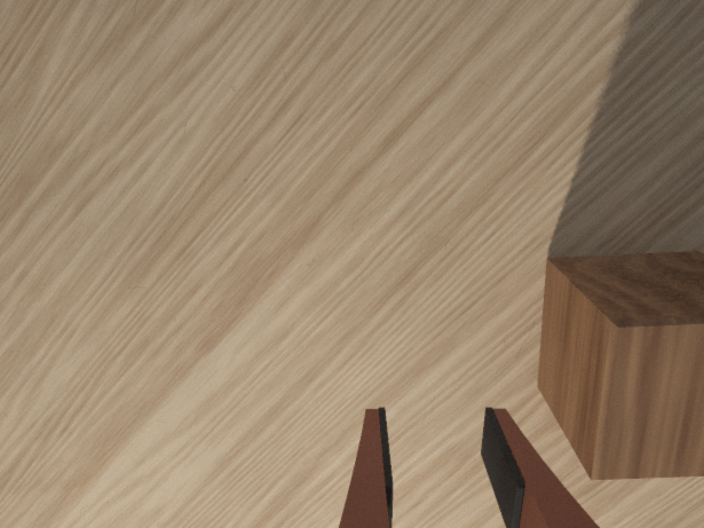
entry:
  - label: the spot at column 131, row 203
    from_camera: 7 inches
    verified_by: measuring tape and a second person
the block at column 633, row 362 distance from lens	5 inches.
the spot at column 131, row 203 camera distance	7 inches.
